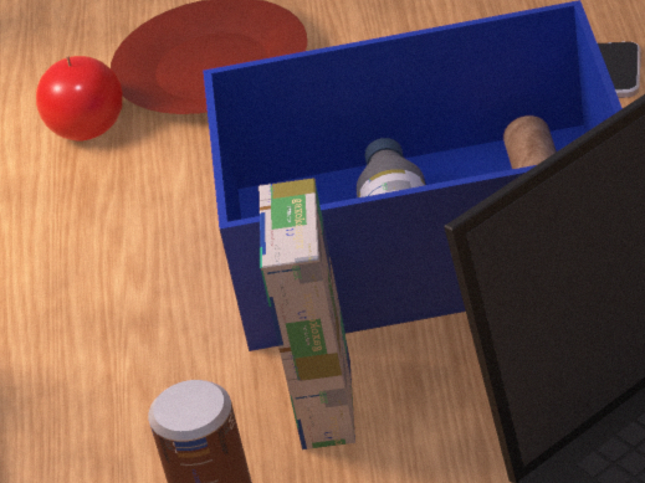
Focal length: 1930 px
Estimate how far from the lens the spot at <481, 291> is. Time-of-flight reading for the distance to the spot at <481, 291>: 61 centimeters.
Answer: 61 centimeters from the camera.
